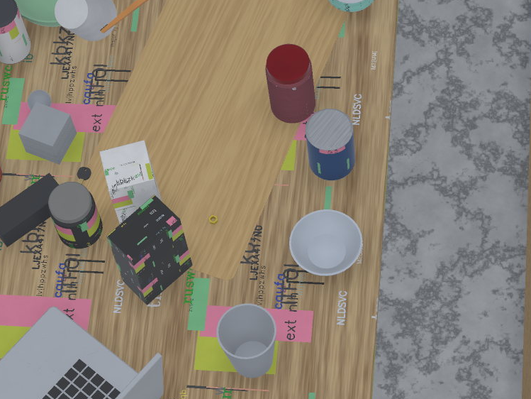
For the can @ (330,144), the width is 0.07 meters.
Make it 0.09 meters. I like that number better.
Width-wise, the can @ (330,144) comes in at 0.07 meters.
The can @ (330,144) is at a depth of 2.76 meters.
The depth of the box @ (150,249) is 2.67 meters.
